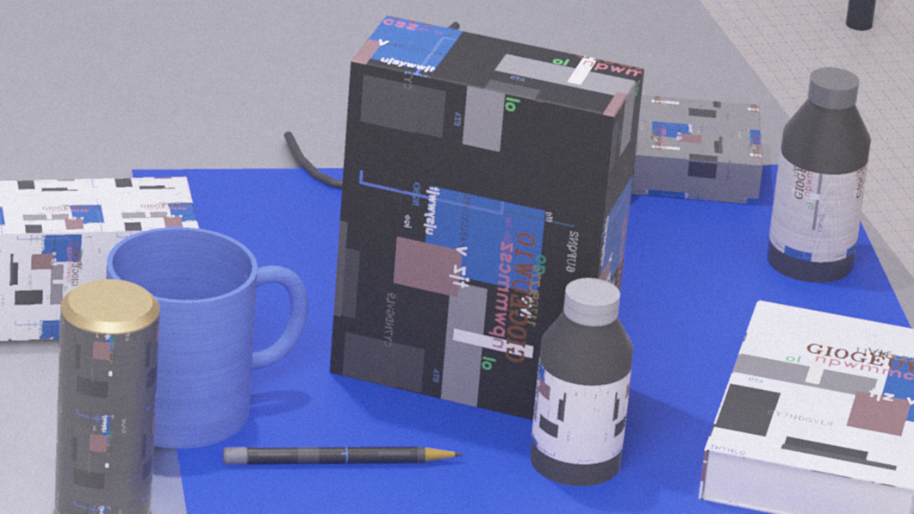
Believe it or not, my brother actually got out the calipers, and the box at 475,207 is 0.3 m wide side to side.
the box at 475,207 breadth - 0.3 m.
